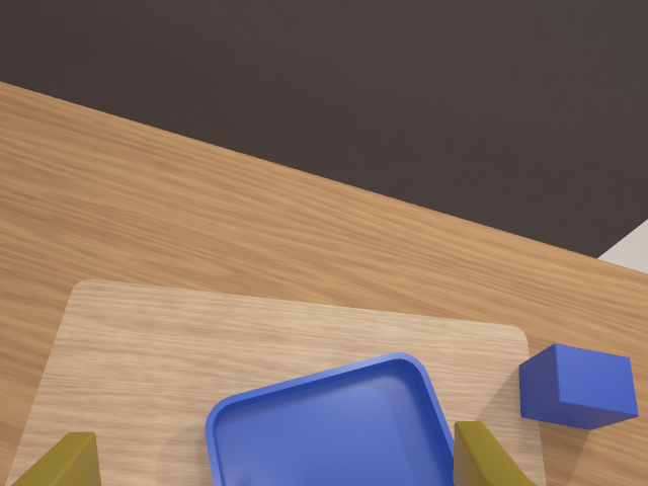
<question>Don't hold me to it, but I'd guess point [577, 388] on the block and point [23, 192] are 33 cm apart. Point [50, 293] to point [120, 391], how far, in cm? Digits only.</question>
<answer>11</answer>
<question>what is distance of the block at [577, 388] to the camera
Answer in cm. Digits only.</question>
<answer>37</answer>
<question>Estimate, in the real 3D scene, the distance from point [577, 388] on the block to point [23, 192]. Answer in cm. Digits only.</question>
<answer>49</answer>
